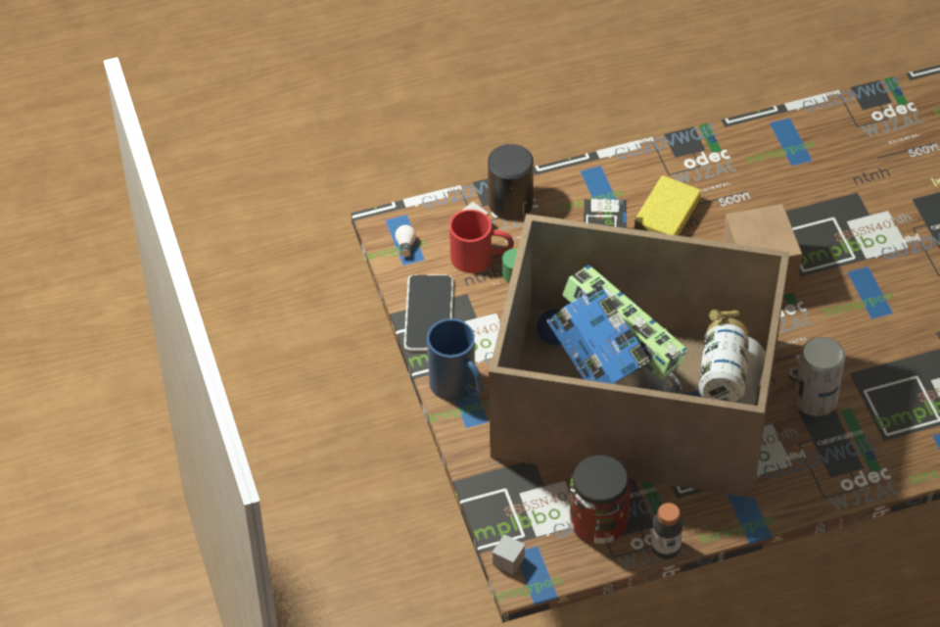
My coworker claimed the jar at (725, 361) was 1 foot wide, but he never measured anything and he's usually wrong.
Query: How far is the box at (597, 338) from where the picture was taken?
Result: 12.4 feet
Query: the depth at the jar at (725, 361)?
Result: 12.5 feet
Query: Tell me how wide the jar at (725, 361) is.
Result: 0.2 feet
